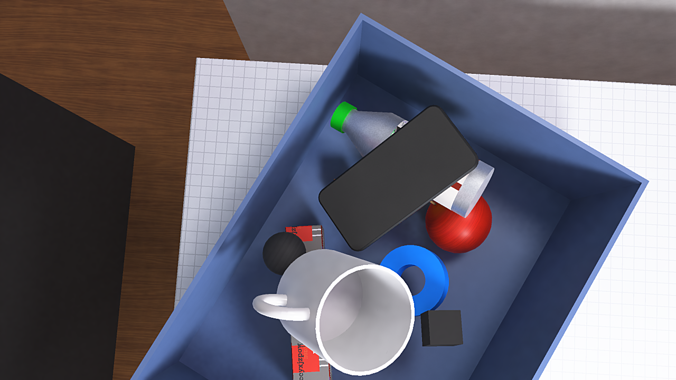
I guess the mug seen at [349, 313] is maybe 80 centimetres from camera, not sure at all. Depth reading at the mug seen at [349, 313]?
The mug seen at [349, 313] sits about 59 centimetres away.

